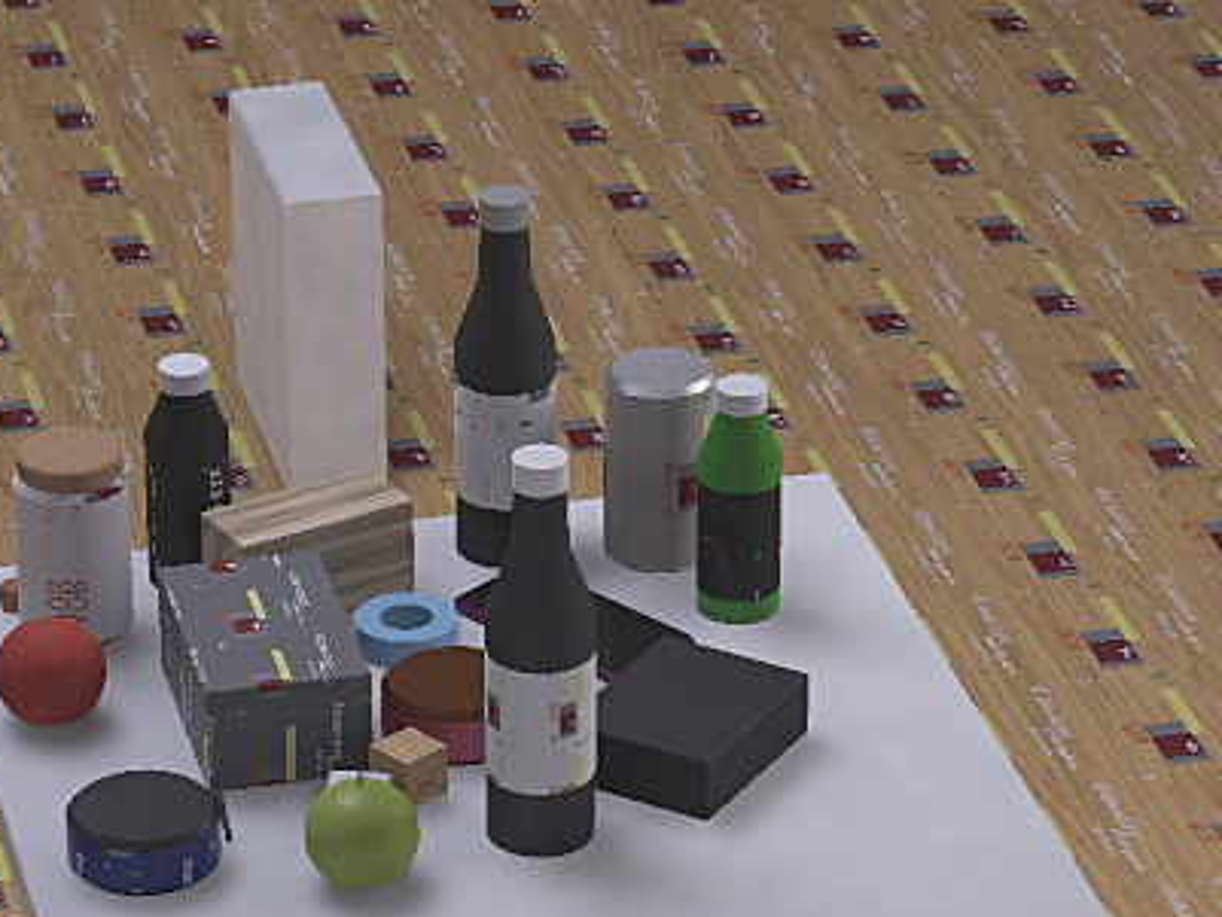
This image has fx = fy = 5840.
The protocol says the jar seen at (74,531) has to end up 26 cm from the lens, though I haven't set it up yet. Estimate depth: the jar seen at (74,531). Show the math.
Actual span ~ 11.2 cm
Endpoints: (68, 427), (76, 619)
Span in the image = sqrt((76 - 68)**2 + (619 - 427)**2) = 192 px
Distance from the camera = focal length * actual span / span in the image = 5840 * 11.2 / 192 = 340.7 cm
